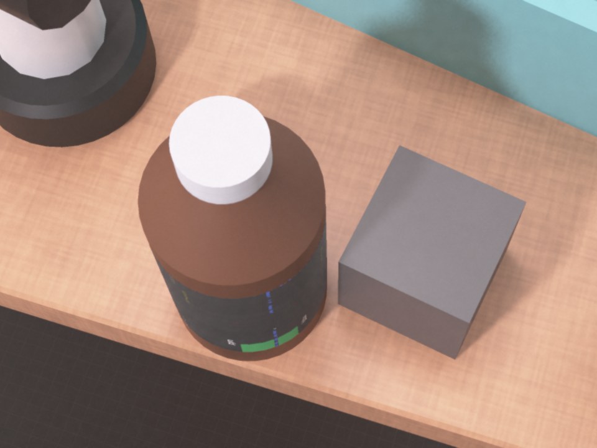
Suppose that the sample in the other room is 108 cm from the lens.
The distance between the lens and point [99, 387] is 143 cm.
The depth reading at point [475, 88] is 51 cm.
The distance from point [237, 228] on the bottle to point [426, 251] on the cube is 9 cm.
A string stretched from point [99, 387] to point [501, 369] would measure 103 cm.
